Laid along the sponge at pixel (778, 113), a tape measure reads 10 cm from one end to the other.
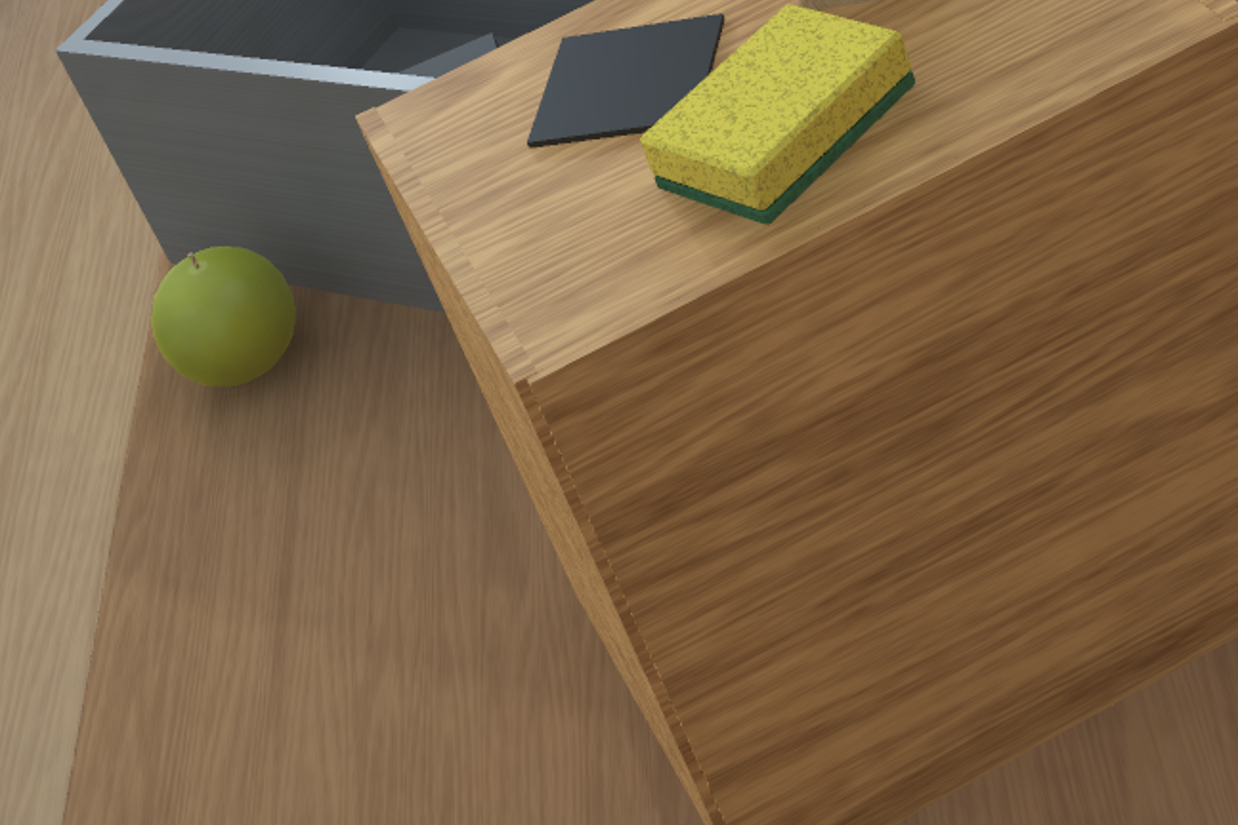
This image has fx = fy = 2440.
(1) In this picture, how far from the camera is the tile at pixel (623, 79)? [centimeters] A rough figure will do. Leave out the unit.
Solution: 102
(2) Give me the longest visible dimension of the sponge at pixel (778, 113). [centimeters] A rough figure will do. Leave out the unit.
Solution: 10
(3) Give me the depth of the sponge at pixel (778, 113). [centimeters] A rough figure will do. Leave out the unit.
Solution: 93
